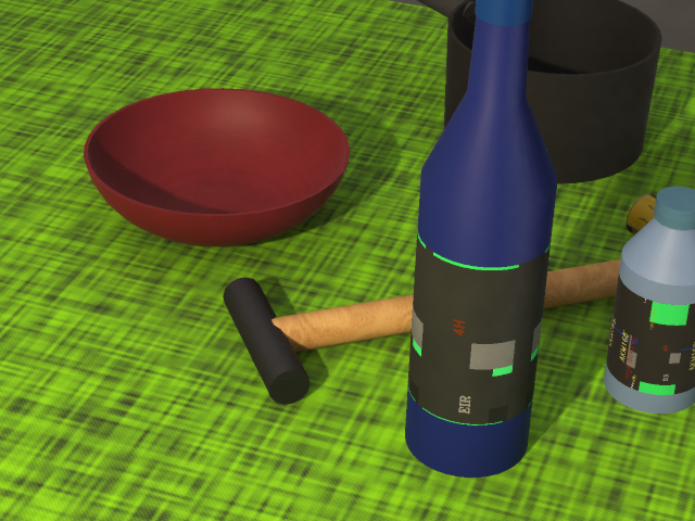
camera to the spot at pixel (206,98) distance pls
It's roughly 128 centimetres from the lens.
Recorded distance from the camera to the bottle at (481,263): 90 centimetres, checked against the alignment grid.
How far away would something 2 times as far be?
That comes to 180 centimetres.
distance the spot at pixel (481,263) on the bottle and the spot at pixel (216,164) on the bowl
Straight line: 43 centimetres.
